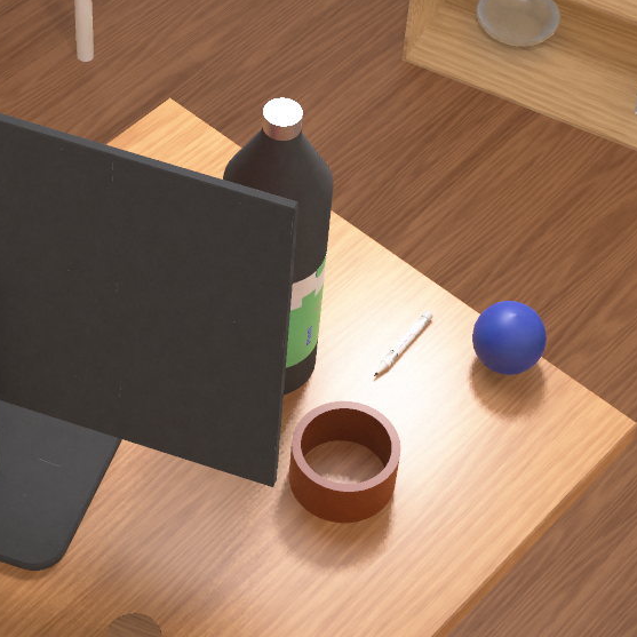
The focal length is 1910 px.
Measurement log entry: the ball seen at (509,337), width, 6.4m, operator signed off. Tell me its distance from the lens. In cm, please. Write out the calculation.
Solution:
6.4m can't be right, so I'll go by the picture.
Physical size: about 6.3 cm
Edge pixels: (483, 363), (534, 312)
Apparent size = sqrt((534 - 483)^2 + (363 - 312)^2) = 72 px
Distance from the camera = focal length * physical size / apparent size = 1910 * 6.3 / 72 = 167.1 cm
